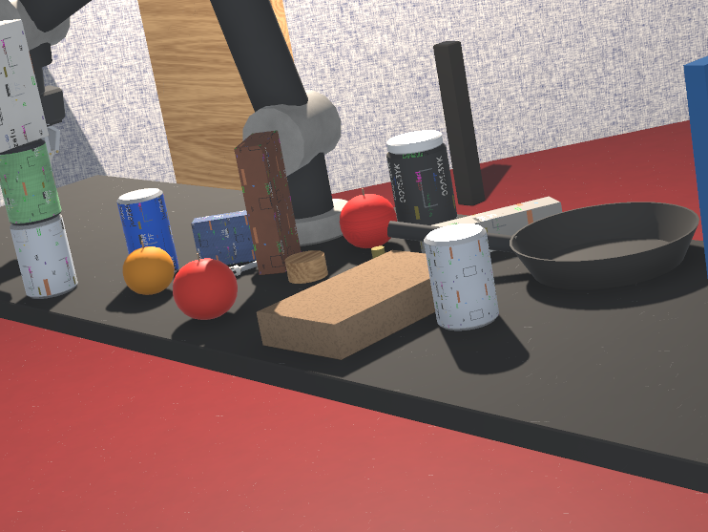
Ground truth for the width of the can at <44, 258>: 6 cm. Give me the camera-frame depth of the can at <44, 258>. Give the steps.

Real size = 6.0 cm (from the question)
Edge pixels: (19, 263), (70, 251)
Apparent size = √((70 − 19)² + (263 − 251)²) = 52 px
Focal length ≈ 1530 px
Distance = focal length × real size ÷ apparent size = 1530 × 6.0 ÷ 52 = 176.5 cm
